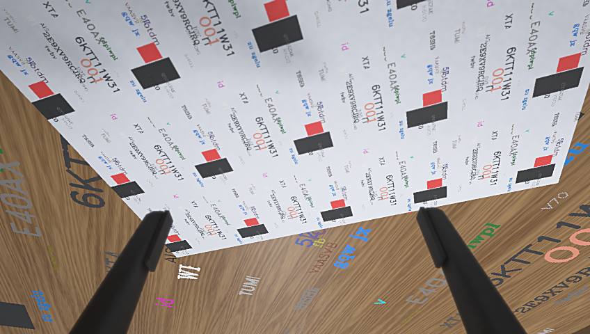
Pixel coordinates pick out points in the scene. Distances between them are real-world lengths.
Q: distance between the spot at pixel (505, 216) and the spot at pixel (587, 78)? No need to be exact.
11cm.

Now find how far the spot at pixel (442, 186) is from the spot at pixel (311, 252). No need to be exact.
12cm.

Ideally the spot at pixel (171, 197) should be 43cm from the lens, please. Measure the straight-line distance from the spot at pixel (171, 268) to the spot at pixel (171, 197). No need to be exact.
9cm.

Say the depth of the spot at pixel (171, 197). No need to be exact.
22cm.

